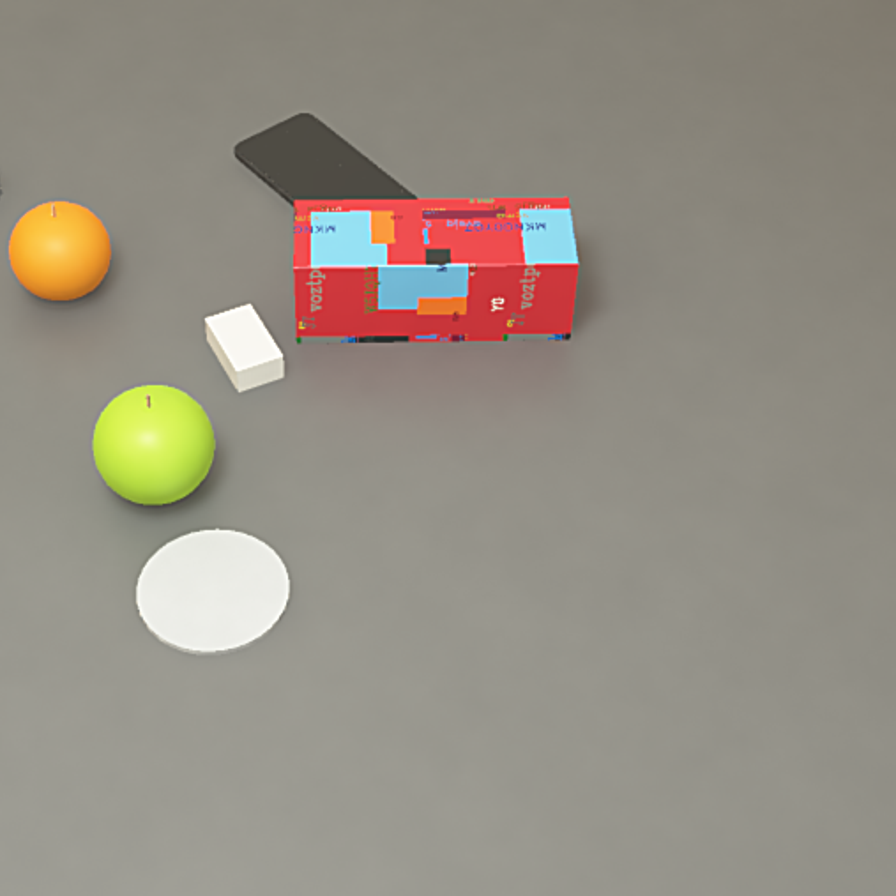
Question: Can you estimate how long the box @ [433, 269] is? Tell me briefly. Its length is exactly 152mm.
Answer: That's given as 152mm.

